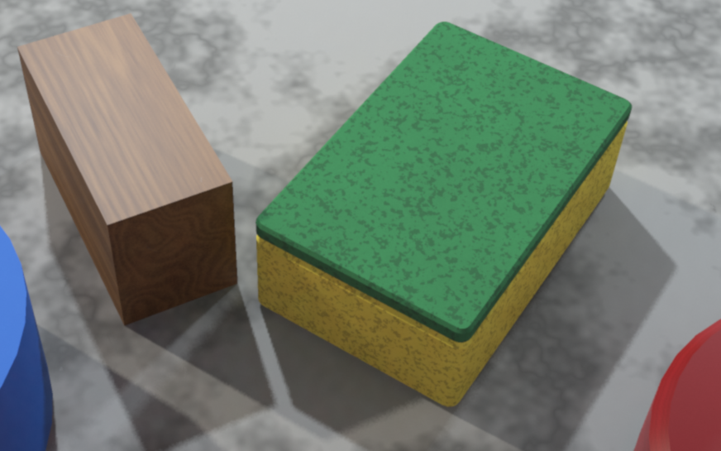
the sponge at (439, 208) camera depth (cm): 36.3
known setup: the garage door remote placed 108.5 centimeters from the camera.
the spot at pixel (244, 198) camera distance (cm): 41.5
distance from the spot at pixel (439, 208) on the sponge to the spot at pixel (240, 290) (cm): 7
